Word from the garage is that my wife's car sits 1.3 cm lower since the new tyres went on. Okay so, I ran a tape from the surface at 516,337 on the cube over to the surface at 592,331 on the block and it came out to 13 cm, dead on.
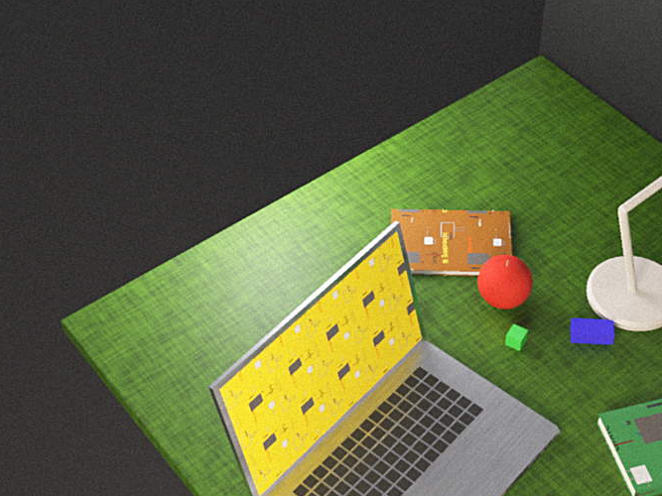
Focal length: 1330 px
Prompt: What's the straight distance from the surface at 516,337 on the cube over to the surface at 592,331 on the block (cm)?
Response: 13 cm

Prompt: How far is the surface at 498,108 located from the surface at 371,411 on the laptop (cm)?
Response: 79 cm

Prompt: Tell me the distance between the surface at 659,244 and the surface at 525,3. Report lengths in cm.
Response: 231 cm

